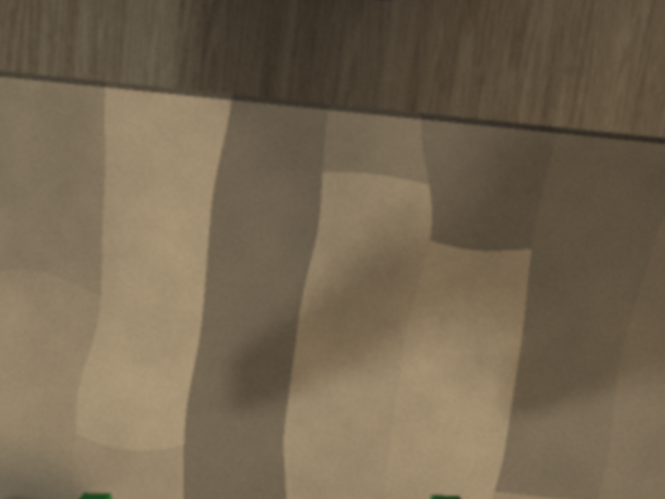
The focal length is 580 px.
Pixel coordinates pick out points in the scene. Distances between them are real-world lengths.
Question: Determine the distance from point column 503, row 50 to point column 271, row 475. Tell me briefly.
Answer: Just about 80.2cm.

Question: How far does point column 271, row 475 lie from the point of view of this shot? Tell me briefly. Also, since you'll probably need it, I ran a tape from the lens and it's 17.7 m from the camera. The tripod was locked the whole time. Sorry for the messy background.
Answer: It looks closer to 17.7cm, so I'd double-check that 17.7 m.

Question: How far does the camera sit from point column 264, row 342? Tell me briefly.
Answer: Roughly 17.2cm.

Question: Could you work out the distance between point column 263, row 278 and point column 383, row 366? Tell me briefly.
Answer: Approximately 4.4cm.

